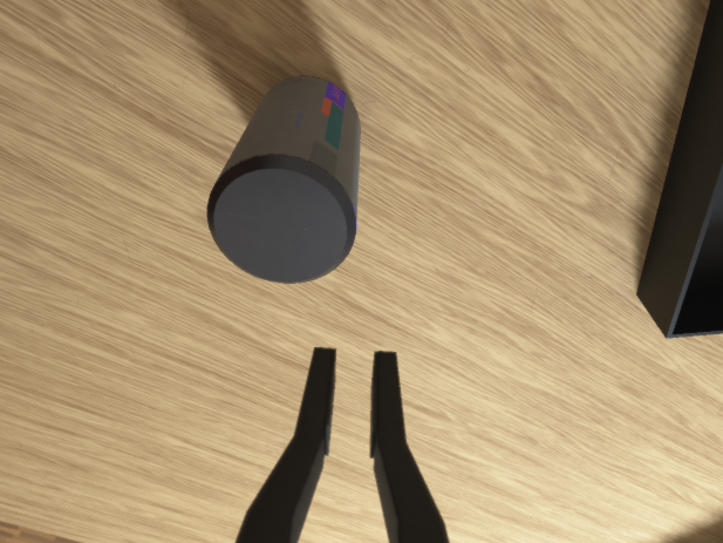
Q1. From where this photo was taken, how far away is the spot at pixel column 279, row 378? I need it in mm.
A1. Looks like 454 millimetres.

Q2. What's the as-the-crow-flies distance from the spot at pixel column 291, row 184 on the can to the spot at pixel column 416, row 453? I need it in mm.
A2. They're about 407 millimetres apart.

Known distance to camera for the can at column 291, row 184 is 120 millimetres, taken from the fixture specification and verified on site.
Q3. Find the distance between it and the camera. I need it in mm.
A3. I'll go with the given 120 millimetres.

